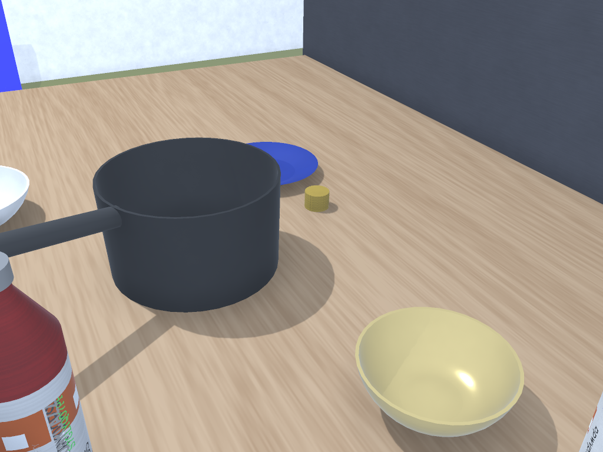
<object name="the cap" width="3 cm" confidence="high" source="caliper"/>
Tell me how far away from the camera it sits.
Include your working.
Physical size ≈ 3.0 cm (as stated)
Endpoints: (304, 198), (328, 198)
Size in the image = 328 - 304 = 24 px
Focal length ≈ 580 px
Distance = focal length × physical size / size in the image = 580 × 3.0 / 24 = 72.5 cm
